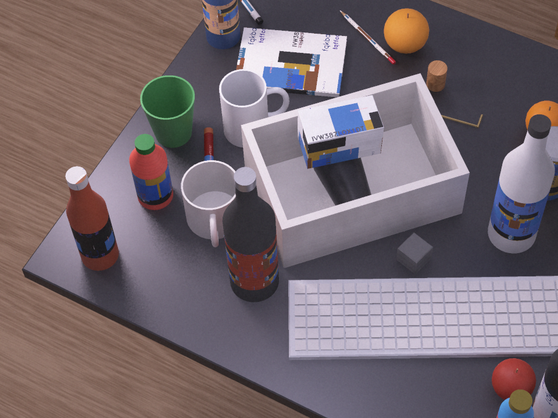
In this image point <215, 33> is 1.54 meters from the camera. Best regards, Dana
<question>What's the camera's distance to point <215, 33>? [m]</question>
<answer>1.54 meters.</answer>
